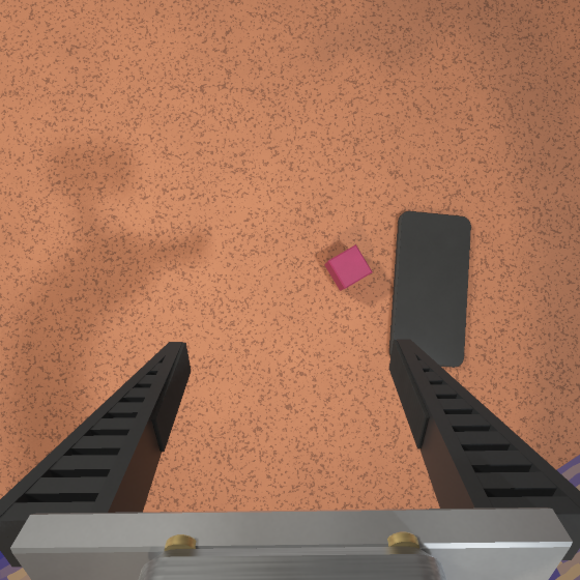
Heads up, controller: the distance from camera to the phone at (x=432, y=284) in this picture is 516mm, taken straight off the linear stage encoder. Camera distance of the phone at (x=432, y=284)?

516mm

